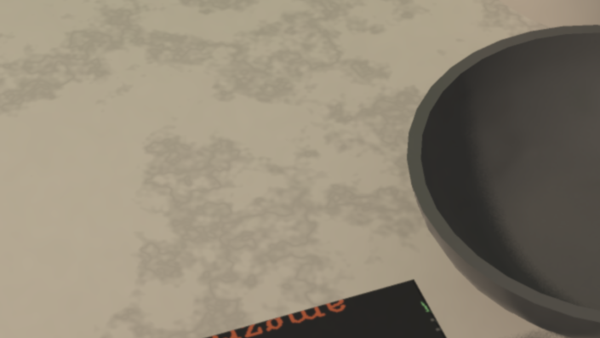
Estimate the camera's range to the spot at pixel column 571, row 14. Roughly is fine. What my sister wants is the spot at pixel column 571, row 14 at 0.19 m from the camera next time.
0.38 m
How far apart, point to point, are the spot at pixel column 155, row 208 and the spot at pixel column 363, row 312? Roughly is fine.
0.09 m
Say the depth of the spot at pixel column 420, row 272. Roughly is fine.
0.33 m
